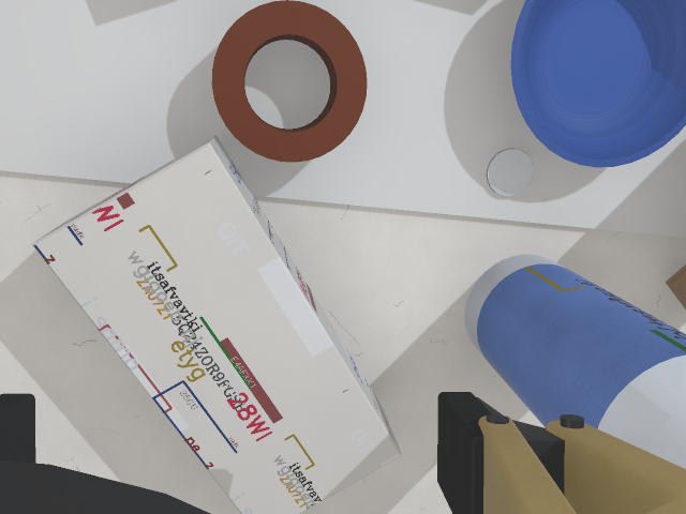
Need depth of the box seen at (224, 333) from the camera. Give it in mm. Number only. 195
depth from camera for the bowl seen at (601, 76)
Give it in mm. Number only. 223
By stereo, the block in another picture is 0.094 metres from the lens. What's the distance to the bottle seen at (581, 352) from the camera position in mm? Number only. 171
